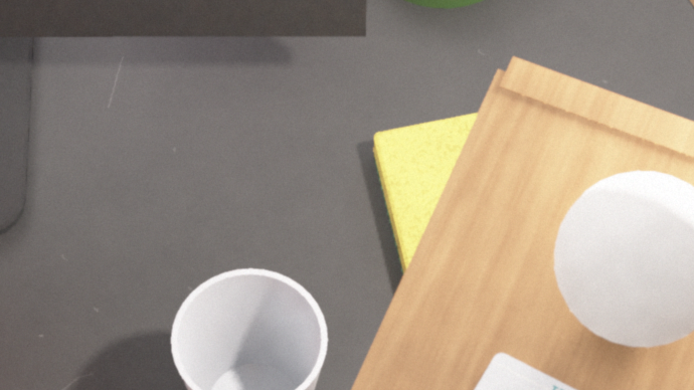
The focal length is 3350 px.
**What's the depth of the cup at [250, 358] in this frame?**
1.89 m.

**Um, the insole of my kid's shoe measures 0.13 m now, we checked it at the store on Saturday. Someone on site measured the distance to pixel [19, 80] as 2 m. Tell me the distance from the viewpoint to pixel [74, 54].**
2.02 m.

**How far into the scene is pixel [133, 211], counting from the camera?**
1.97 m.

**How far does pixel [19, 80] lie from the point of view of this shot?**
2 m.

